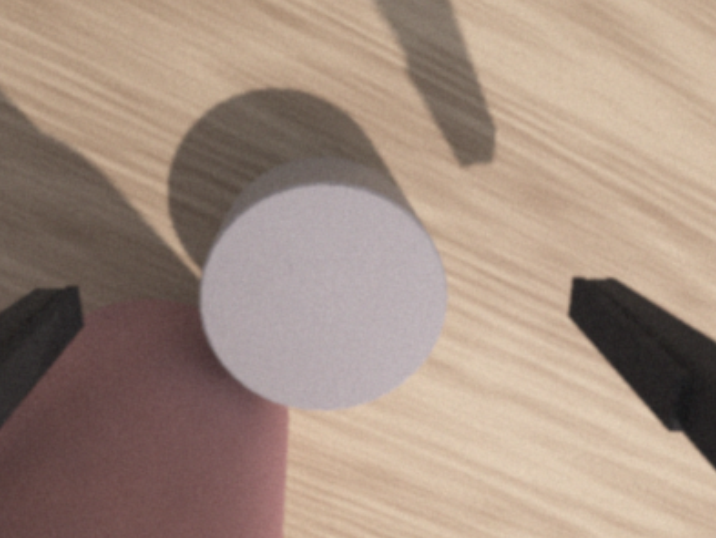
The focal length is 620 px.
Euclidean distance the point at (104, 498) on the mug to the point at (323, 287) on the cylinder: 2.3 in.
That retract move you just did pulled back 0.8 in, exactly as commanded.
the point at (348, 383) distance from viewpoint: 5.6 in.
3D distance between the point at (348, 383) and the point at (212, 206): 2.2 in.
